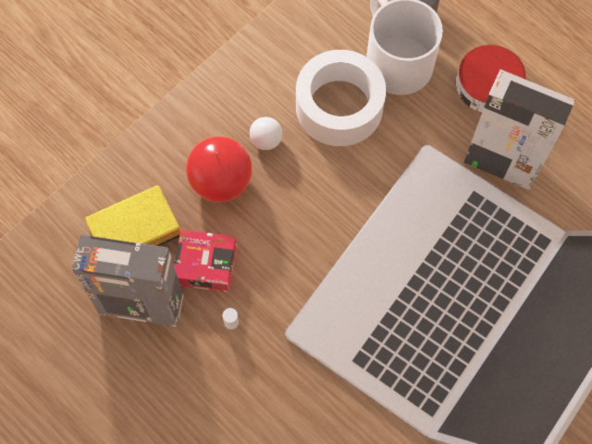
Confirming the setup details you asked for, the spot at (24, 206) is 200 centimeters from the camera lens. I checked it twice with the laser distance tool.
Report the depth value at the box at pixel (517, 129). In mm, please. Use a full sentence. The box at pixel (517, 129) has a depth from the camera of 1170 mm.
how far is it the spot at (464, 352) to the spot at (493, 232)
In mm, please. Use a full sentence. Taking depth into account, the spot at (464, 352) and the spot at (493, 232) are 153 mm apart.
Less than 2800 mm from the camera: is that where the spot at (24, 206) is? Yes.
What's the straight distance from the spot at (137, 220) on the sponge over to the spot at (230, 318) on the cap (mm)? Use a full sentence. Between the spot at (137, 220) on the sponge and the spot at (230, 318) on the cap, the distance is 165 mm.
